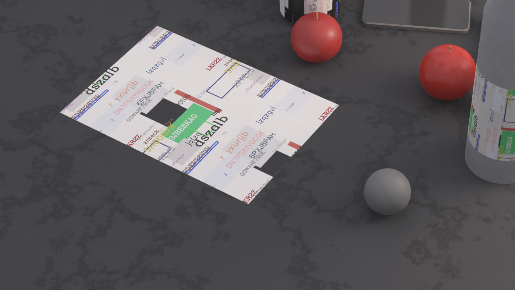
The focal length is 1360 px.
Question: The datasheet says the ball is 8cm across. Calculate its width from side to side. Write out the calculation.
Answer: Physical size = 8.0 cm (given)
Answer: 8.0 cm
